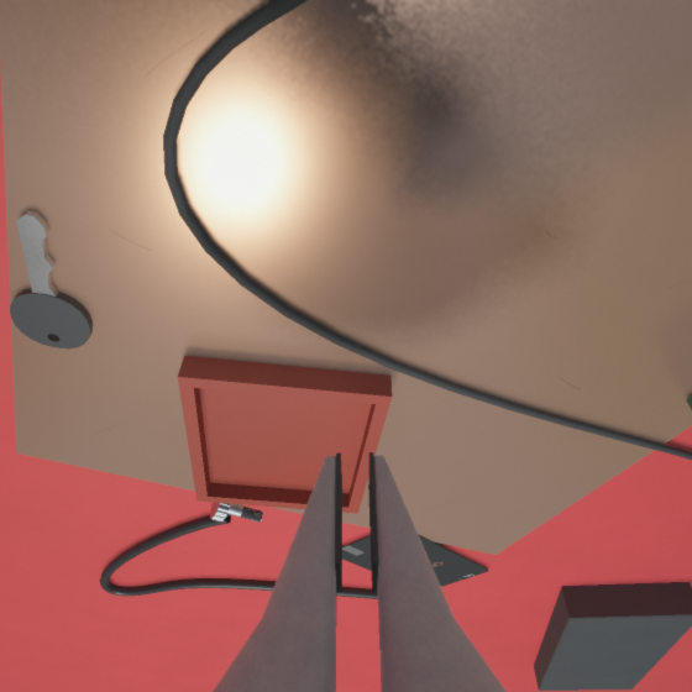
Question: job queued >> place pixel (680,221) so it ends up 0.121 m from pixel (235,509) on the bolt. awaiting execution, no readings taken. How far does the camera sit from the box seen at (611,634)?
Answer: Roughly 0.36 m

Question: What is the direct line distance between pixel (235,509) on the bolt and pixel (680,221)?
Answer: Roughly 0.22 m

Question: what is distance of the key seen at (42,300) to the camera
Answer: Roughly 0.177 m

